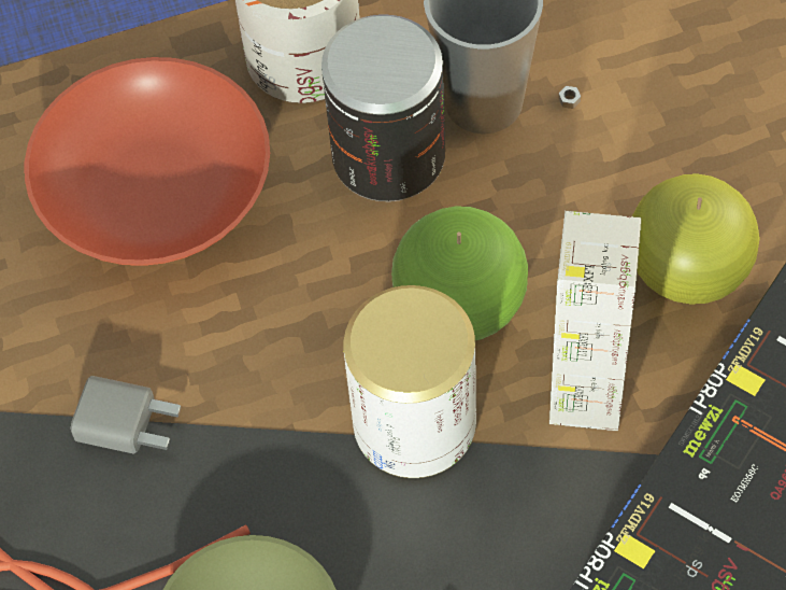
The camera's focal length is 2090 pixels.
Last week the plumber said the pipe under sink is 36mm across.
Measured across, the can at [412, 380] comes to 71mm.
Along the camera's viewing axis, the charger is 1243mm out.
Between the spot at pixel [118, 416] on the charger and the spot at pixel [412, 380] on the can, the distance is 198mm.
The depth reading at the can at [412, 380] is 1160mm.
